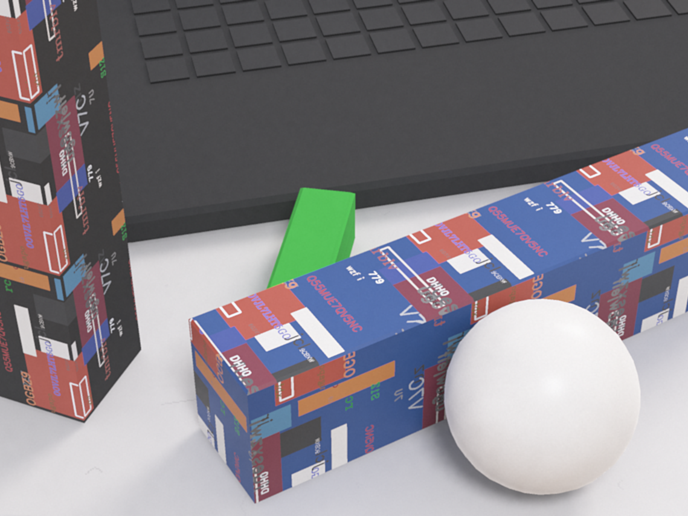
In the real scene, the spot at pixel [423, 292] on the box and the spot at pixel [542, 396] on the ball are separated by 0.06 m, point to point.
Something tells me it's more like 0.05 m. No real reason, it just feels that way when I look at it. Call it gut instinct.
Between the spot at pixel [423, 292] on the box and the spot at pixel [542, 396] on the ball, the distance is 0.06 m.
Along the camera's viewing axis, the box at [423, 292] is 0.44 m out.
